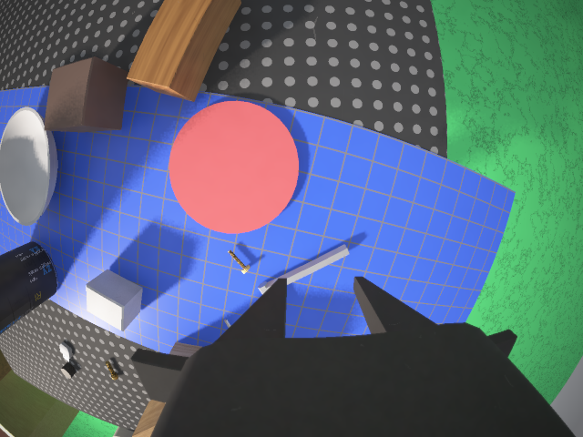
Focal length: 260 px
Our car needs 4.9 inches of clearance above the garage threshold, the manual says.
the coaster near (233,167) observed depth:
7 inches
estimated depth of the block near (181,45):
4 inches
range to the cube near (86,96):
4 inches
